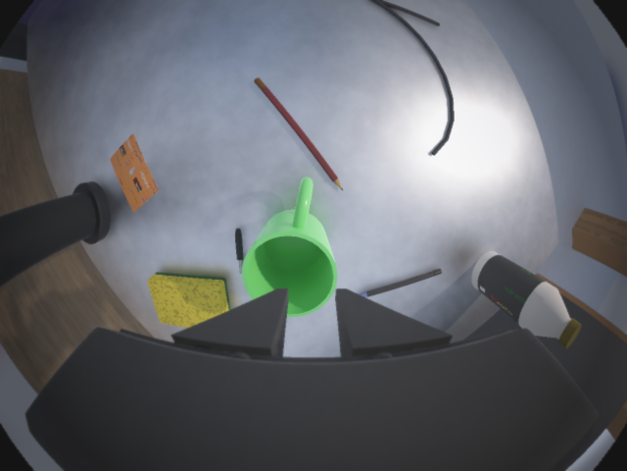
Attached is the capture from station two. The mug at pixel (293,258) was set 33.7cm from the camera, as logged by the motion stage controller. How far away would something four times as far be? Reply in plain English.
It works out to 134.8cm.

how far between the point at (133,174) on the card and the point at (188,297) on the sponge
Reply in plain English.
I get 23cm.

